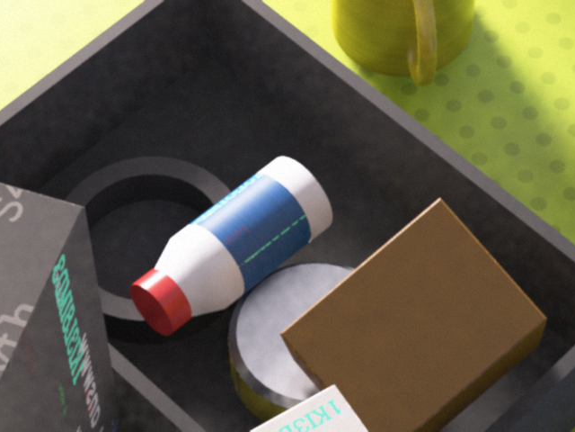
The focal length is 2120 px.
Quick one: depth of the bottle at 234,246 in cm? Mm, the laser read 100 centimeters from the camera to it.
100 centimeters

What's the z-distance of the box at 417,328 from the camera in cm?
90.7 centimeters

